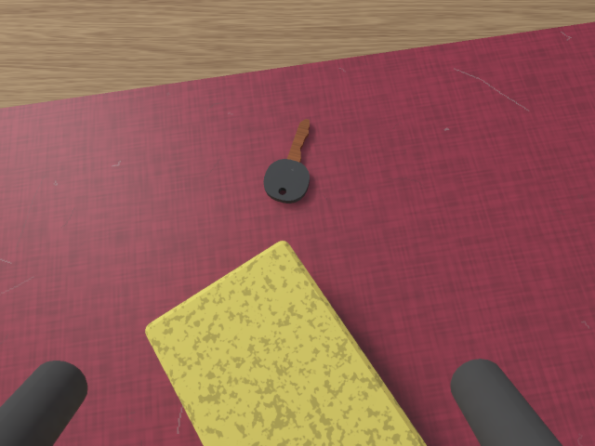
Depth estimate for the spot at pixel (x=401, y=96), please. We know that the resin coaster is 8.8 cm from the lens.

23.6 cm

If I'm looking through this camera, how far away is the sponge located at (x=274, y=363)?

15.5 cm

